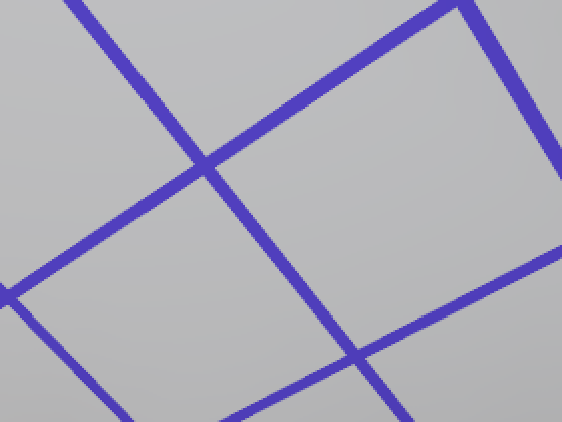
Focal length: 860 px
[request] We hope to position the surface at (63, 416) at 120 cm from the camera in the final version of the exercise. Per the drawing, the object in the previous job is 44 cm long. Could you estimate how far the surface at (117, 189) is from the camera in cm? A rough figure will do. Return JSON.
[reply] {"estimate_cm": 11}
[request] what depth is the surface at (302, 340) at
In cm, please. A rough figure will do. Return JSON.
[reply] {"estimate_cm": 12}
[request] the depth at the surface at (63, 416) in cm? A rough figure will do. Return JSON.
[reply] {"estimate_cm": 12}
